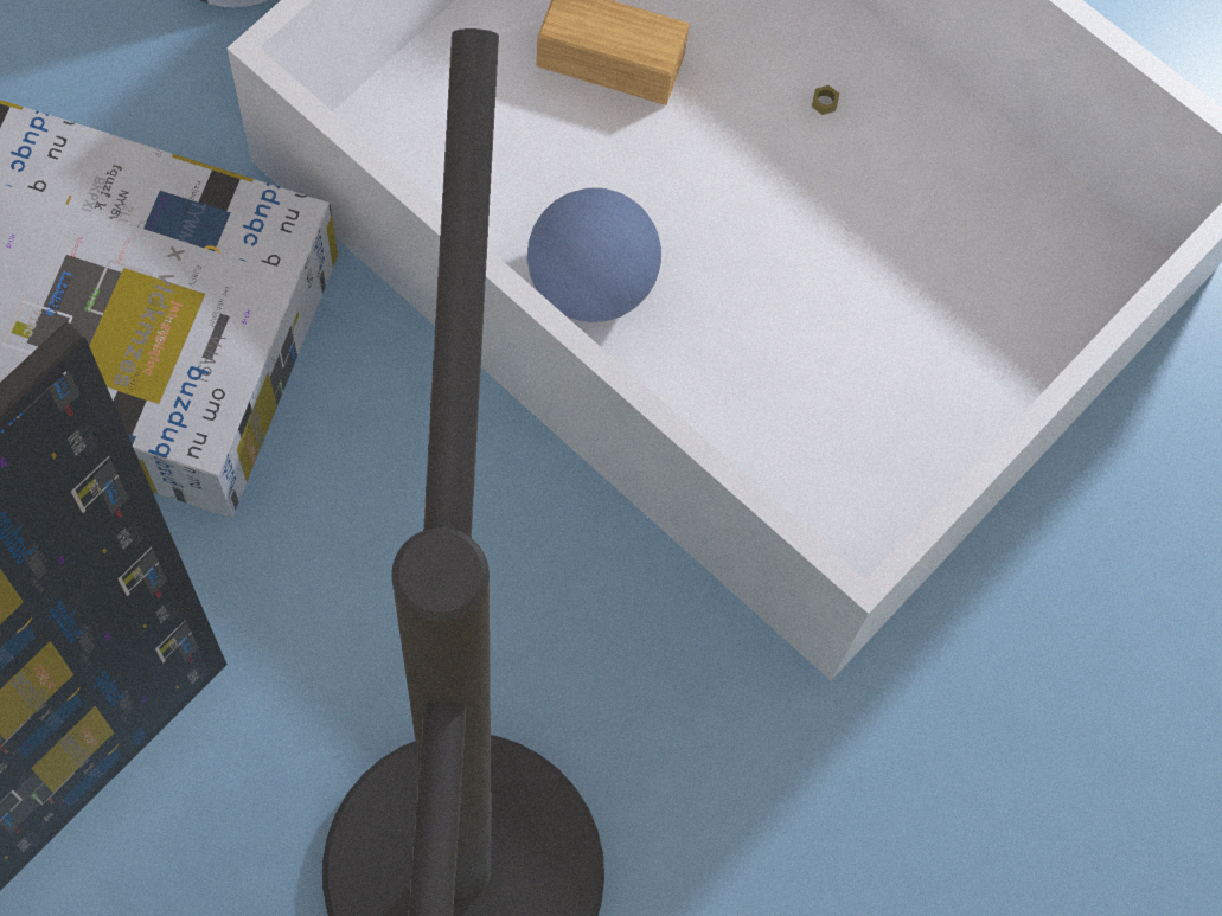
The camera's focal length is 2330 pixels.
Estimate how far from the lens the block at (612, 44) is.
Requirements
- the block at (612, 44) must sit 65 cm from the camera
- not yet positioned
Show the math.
Physical size ≈ 7.4 cm
Edge pixels: (542, 24), (680, 64)
Size in pixels = √((680 - 542)² + (64 - 24)²) = 144 px
Depth = focal length · physical size / size in pixels = 2330 · 7.4 / 144 = 119.7 cm
